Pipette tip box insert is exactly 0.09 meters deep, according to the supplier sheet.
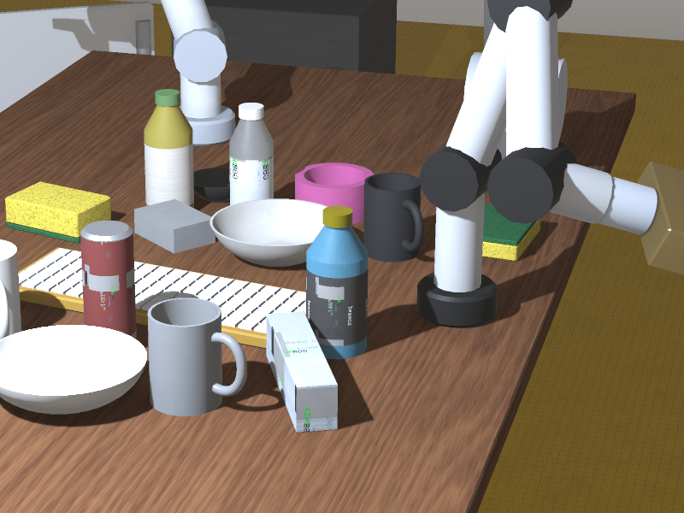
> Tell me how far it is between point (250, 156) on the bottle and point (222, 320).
Roughly 0.32 meters.
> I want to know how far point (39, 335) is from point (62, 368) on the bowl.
Roughly 0.04 meters.
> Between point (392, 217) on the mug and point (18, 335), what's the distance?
Roughly 0.49 meters.
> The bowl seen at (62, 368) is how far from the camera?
Roughly 1.82 meters.
